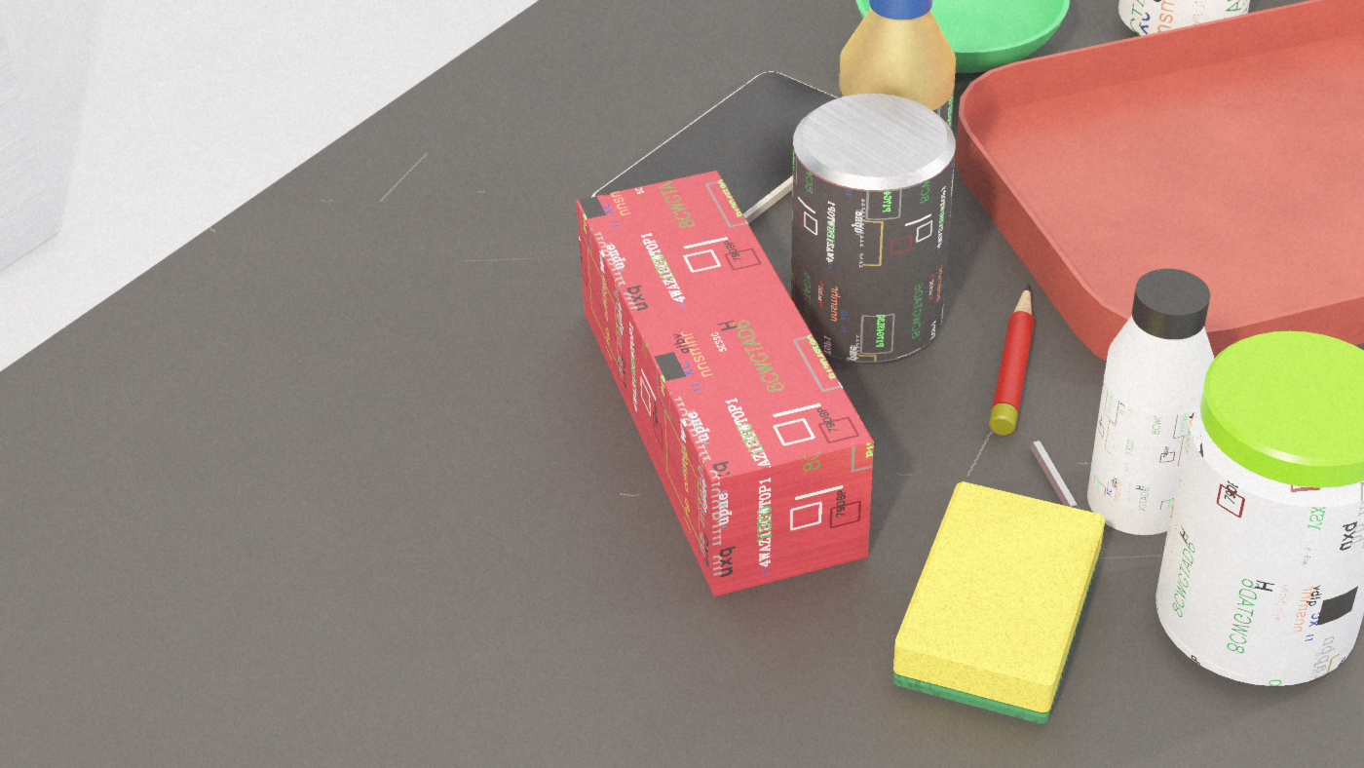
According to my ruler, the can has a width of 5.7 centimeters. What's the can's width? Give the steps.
Actual size: about 5.7 cm (given)
There's nothing to calculate: the width is 5.7 cm.
